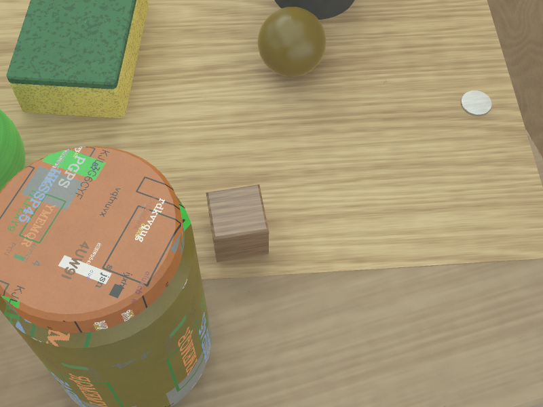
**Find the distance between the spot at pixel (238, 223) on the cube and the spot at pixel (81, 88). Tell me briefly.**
roughly 13.1 cm

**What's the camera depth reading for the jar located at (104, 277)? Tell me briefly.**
Somewhere near 26.7 cm.

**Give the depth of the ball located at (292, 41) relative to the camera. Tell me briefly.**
It's about 44.6 cm away.

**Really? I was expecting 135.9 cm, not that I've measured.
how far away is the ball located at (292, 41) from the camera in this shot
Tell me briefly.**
44.6 cm, roughly.

